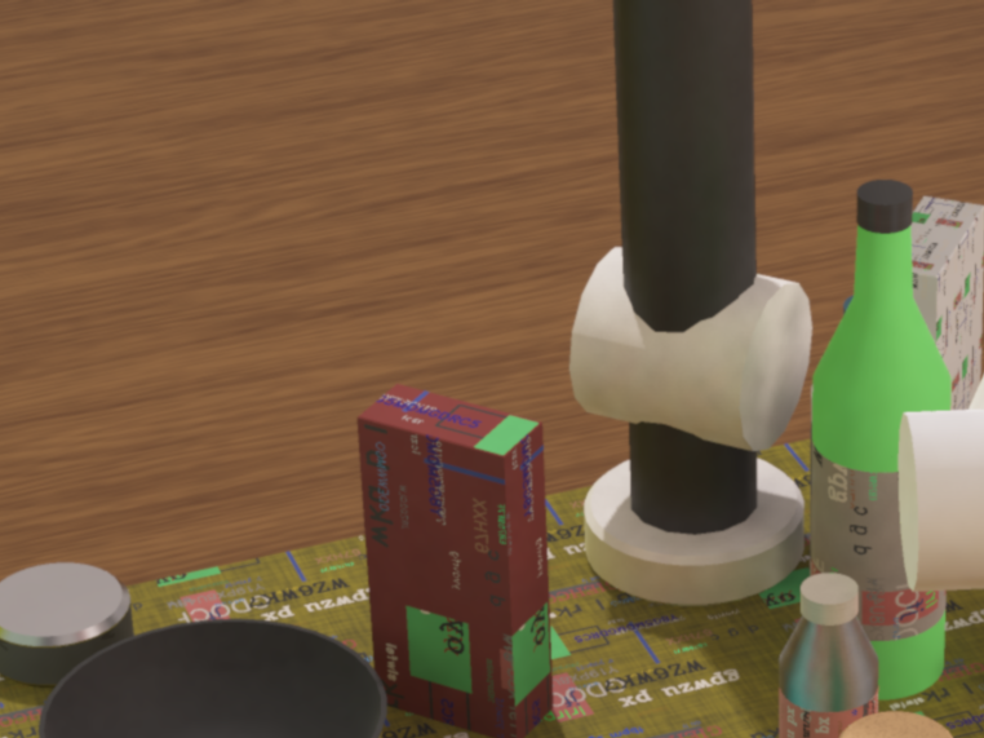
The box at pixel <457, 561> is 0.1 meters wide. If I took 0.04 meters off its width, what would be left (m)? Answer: 0.06
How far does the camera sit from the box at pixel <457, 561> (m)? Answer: 2.05
